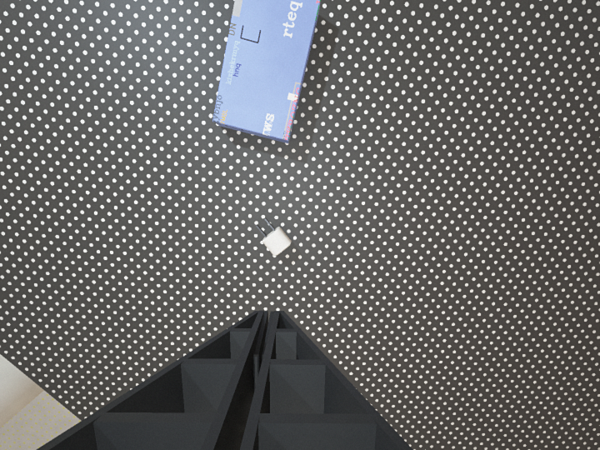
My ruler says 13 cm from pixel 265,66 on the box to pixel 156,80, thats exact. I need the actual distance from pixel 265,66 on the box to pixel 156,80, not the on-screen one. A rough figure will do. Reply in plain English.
That's given as 13 cm.
